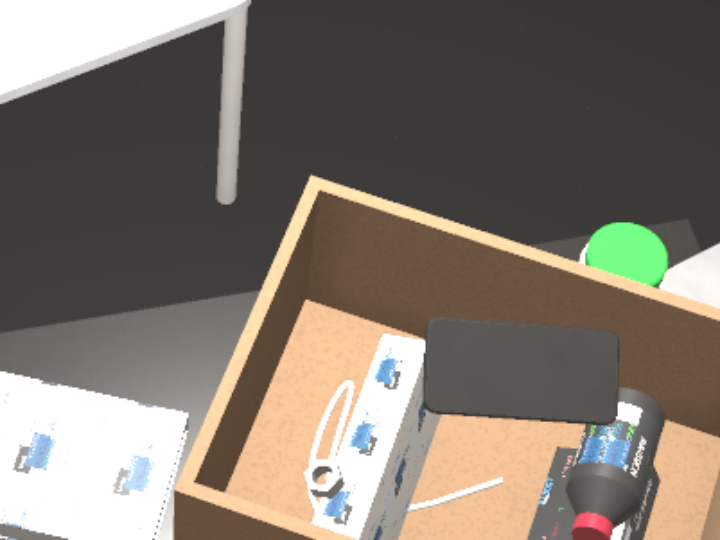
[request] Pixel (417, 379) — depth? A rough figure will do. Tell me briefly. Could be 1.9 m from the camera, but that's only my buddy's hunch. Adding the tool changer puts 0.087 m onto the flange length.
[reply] About 1.6 m.
